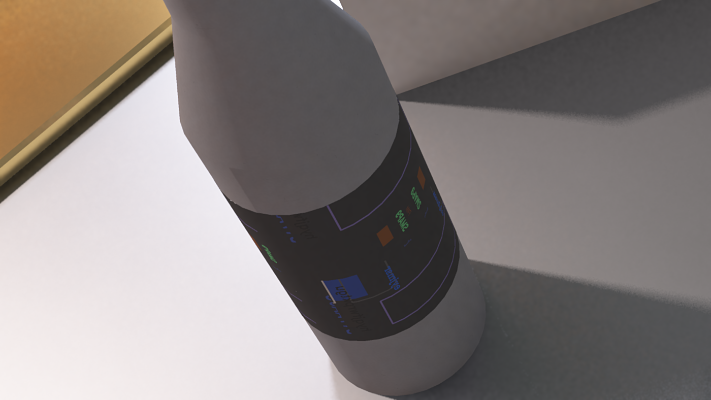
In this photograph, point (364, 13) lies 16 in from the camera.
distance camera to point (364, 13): 16 in.
